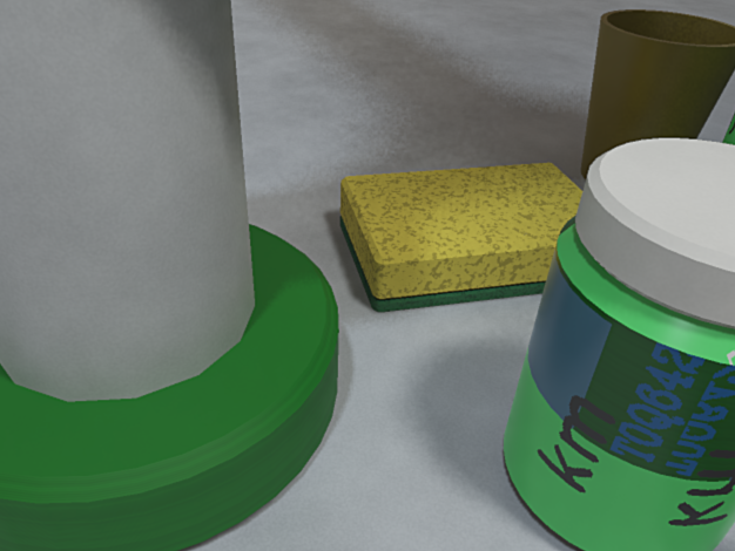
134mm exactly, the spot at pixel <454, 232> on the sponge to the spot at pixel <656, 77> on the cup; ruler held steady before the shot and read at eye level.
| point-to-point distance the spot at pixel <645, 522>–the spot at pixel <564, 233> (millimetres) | 71 |
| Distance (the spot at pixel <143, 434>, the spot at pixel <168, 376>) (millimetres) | 16 |
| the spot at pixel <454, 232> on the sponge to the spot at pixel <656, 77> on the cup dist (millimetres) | 134 |
